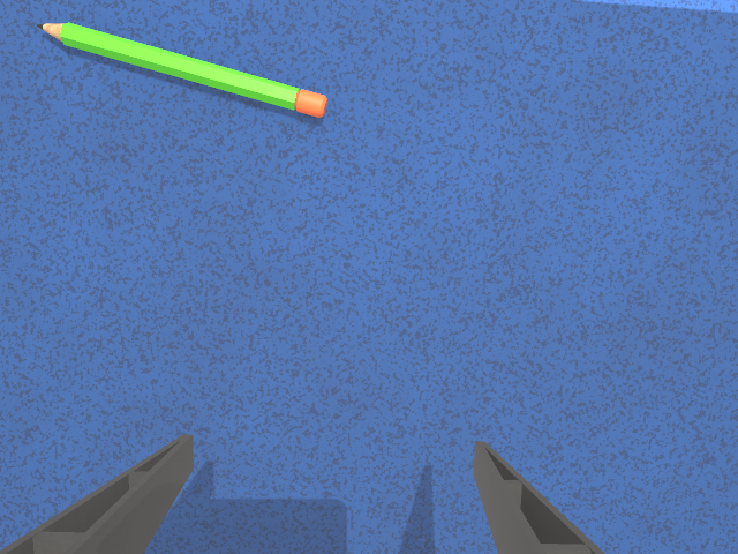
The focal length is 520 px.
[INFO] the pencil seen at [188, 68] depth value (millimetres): 180
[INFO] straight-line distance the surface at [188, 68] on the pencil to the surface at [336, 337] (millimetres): 109
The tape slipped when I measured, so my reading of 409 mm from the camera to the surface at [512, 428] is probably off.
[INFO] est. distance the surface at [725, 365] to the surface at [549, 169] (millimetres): 102
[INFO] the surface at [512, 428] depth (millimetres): 202
